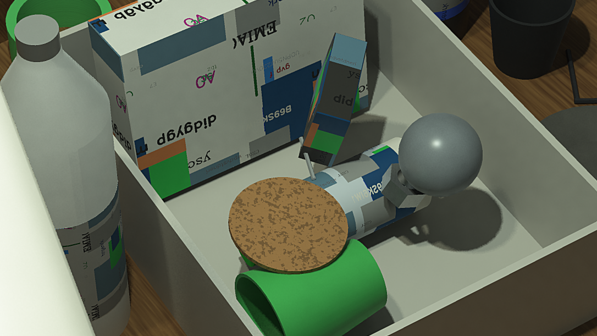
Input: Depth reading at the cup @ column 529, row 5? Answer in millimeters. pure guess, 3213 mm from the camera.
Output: 1616
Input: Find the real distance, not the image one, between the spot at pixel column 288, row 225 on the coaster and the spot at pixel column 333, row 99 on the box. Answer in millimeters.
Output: 111
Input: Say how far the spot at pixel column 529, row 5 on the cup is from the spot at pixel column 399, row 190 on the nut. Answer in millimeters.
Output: 292
